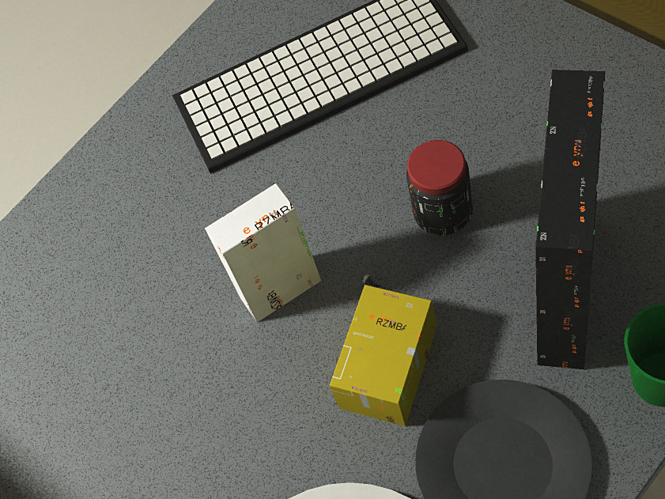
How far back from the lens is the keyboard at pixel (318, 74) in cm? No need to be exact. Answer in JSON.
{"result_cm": 150}
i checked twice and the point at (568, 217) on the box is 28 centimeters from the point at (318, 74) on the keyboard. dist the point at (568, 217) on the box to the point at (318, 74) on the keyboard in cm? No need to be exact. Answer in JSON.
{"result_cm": 28}
